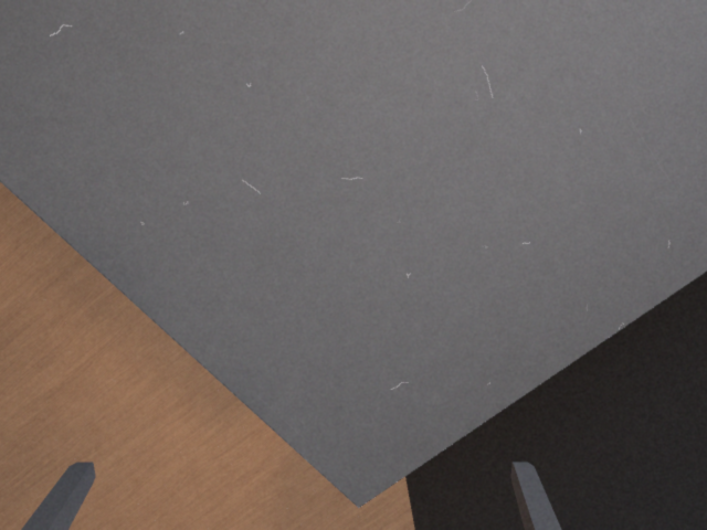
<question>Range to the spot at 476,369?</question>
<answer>roughly 16.6 in</answer>
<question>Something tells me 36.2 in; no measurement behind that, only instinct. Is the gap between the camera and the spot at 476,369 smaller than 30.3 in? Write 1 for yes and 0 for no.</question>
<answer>1</answer>
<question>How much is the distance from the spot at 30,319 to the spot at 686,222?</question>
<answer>roughly 51.4 in</answer>
